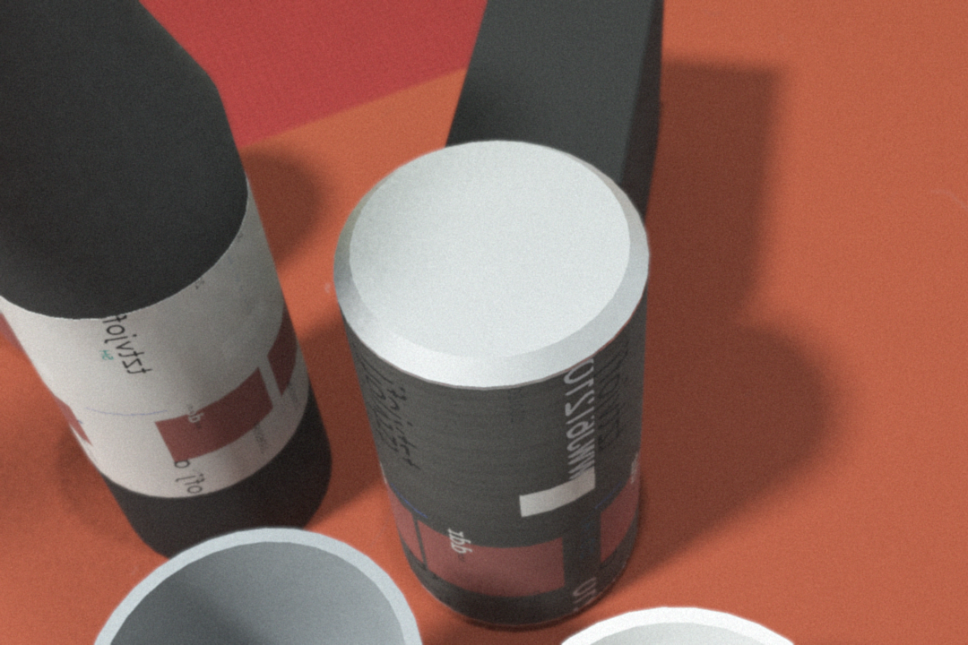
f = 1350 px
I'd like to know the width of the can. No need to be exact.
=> ~6cm.
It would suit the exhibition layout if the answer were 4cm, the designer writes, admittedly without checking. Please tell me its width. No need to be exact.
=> ~6cm.
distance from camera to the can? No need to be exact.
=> ~26cm.
